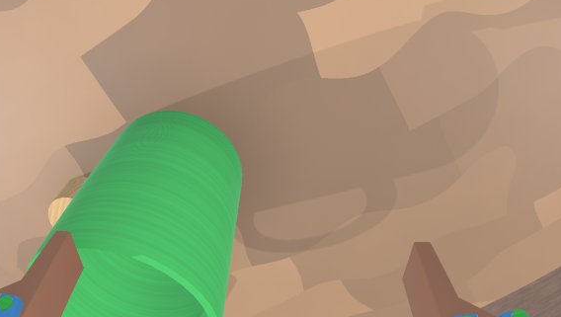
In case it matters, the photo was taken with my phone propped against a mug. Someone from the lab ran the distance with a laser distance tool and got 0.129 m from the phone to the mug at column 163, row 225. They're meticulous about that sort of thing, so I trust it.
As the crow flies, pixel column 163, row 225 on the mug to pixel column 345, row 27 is 0.123 m.
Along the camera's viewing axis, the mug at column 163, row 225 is 0.129 m out.
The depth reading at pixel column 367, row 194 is 0.23 m.
